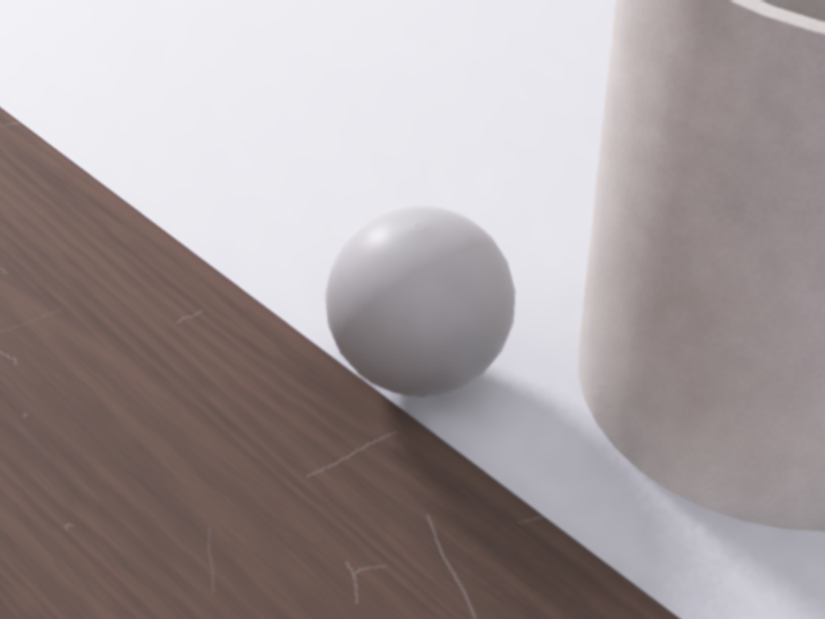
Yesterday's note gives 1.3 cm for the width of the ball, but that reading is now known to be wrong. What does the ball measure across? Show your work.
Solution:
Distance ≈ 27.1 cm
Edge pixels: (353, 368), (488, 232)
Apparent span = sqrt((488 - 353)^2 + (368 - 232)^2) = 192 px
Focal length ≈ 1340 px
Real span = distance * apparent span / focal length = 27.1 * 192 / 1340 = 3.9 cm
